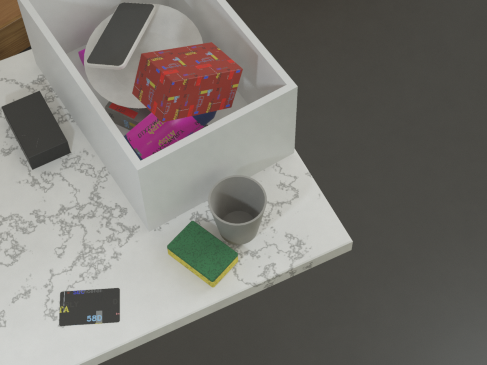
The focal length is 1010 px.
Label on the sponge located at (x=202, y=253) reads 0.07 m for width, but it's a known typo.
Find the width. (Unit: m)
The sponge located at (x=202, y=253): about 0.06 m.

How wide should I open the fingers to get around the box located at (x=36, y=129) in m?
0.07 m

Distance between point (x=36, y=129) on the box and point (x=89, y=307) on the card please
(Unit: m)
It comes to 0.31 m.

